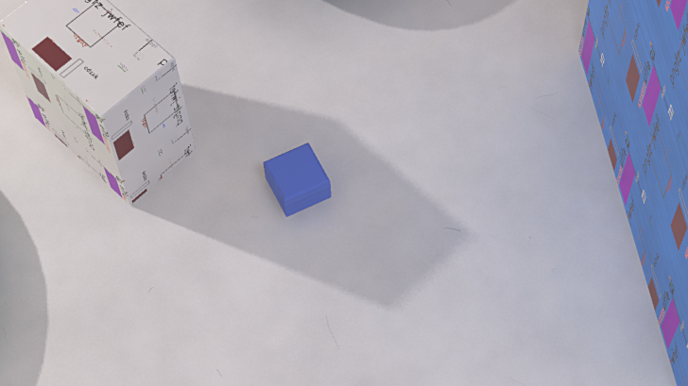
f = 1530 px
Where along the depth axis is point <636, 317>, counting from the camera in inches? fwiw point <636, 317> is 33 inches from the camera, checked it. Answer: It's 33 inches away.
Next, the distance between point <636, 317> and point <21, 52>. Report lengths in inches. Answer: Straight line: 14.3 inches.
